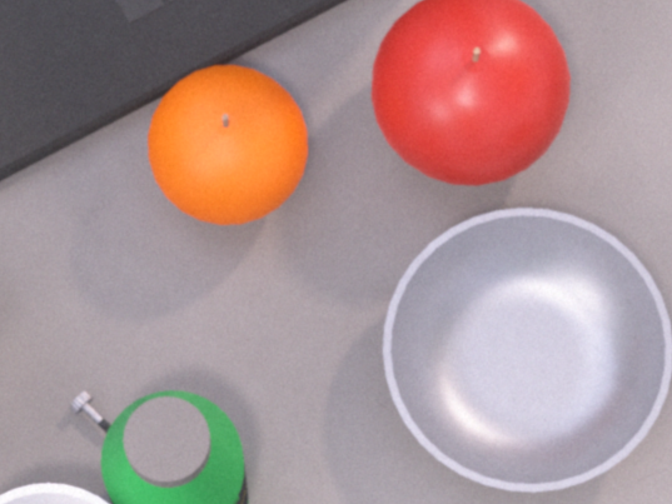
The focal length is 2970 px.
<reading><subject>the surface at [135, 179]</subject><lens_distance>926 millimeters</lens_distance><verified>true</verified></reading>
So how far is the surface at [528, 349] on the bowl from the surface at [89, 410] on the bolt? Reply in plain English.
The surface at [528, 349] on the bowl and the surface at [89, 410] on the bolt are 135 millimeters apart.
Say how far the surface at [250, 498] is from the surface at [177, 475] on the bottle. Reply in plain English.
In the real scene, the surface at [177, 475] on the bottle and the surface at [250, 498] are separated by 112 millimeters, point to point.
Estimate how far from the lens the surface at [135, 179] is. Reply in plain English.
The distance between the lens and the surface at [135, 179] is 926 millimeters.
